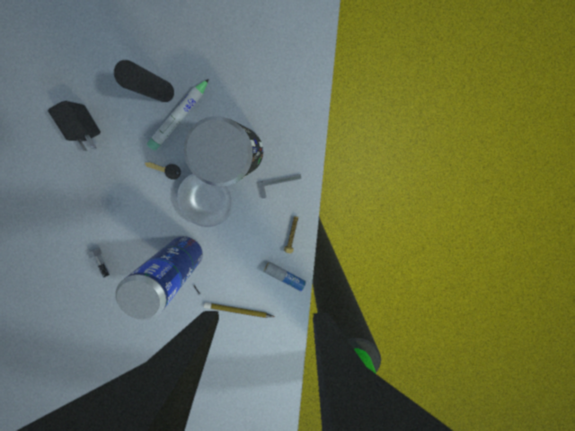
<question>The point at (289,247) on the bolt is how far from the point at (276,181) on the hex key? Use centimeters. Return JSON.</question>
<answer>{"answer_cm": 9.9}</answer>
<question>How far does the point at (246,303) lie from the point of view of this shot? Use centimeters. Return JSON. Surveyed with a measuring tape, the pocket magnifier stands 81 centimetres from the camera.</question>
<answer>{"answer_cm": 42.9}</answer>
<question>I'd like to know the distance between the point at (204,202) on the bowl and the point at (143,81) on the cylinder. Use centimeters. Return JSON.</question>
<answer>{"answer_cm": 16.4}</answer>
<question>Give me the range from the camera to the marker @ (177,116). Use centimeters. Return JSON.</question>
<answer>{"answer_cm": 34.6}</answer>
